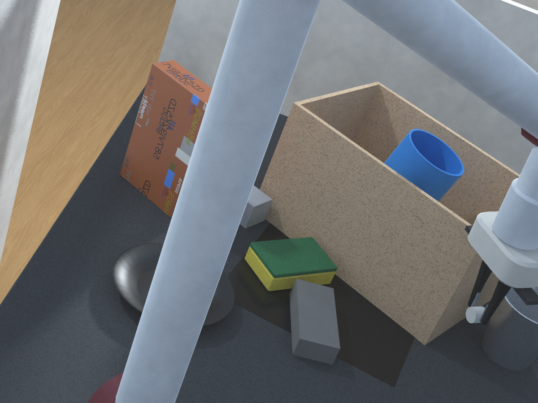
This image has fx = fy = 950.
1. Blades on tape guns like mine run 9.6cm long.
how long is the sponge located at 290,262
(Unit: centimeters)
about 10.5cm
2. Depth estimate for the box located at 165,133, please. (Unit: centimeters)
about 118.5cm
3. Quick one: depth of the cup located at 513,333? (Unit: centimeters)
about 115.3cm
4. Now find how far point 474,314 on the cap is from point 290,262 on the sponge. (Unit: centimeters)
about 24.4cm
